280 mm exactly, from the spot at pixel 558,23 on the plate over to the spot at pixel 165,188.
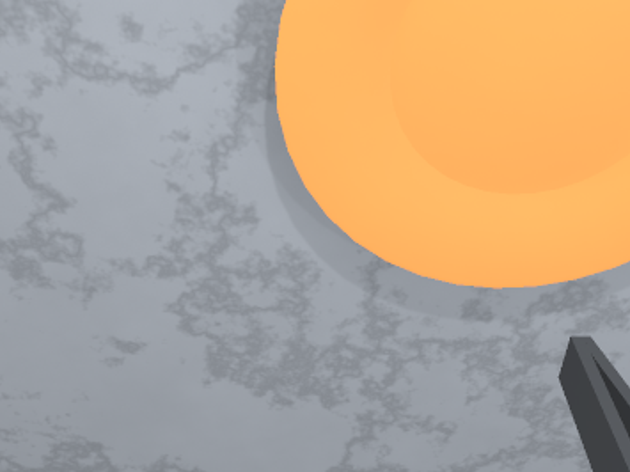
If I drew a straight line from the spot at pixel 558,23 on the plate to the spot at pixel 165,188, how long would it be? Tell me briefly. Straight line: 280 mm.
